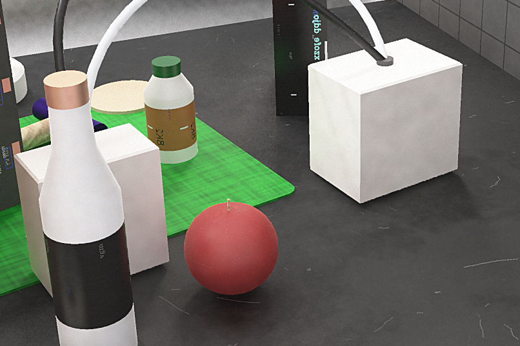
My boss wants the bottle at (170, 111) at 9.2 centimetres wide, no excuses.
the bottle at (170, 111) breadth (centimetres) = 5.1
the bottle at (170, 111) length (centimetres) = 11.4
